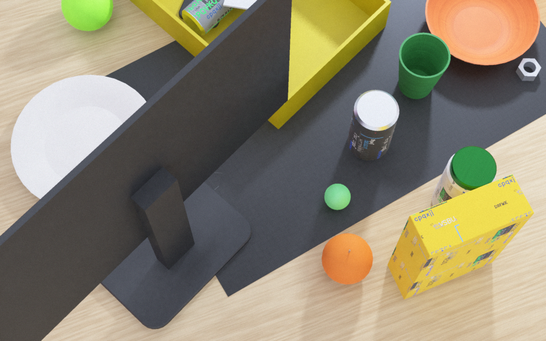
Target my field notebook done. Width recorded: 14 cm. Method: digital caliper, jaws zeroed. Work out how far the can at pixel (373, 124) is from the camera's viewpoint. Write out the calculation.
Real size ≈ 6.3 cm
Edge pixels: (351, 119), (393, 130)
Size in pixels = √((393 - 351)² + (130 - 119)²) = 43 px
Focal length ≈ 890 px
Depth = focal length · real size / size in pixels = 890 · 6.3 / 43 = 130.4 cm
